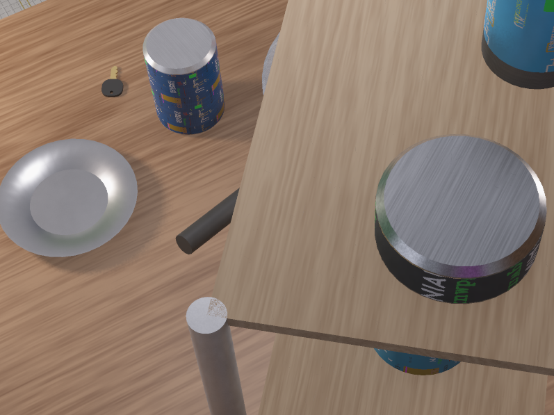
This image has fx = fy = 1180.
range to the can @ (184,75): 117.5 cm
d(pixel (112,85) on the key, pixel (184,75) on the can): 15.4 cm
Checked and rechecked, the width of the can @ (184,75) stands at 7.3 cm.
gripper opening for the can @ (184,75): 7.3 cm
